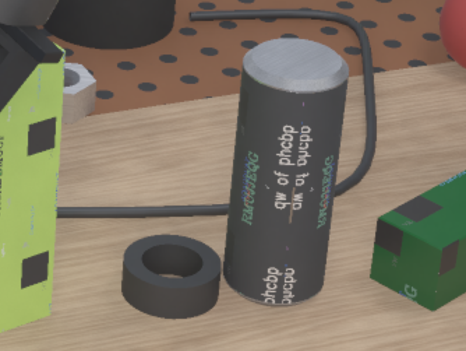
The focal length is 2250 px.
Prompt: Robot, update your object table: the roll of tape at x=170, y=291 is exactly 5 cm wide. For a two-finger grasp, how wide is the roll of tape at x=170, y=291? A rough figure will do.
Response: 5 cm

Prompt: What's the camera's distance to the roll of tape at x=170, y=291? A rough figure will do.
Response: The depth is 115 cm.

